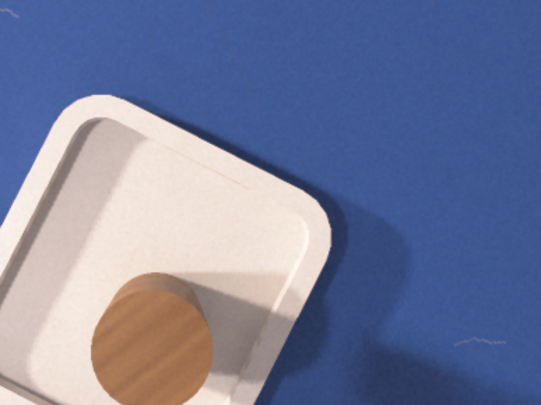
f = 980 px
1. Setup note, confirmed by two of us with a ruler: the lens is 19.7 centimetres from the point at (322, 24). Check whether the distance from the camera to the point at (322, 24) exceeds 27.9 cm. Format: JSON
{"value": false}
